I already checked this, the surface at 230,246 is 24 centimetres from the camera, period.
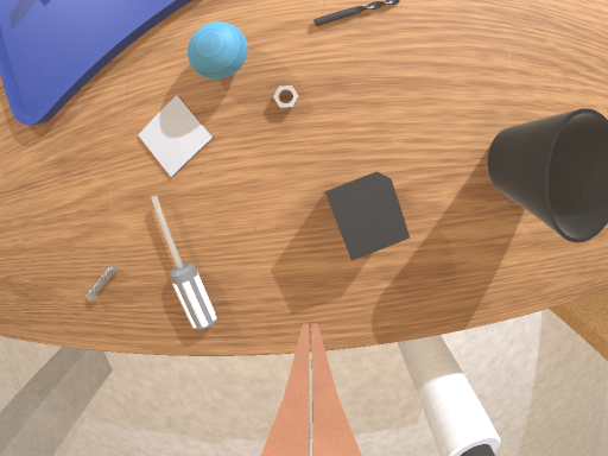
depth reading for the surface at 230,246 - 24 centimetres
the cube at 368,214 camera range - 19 centimetres
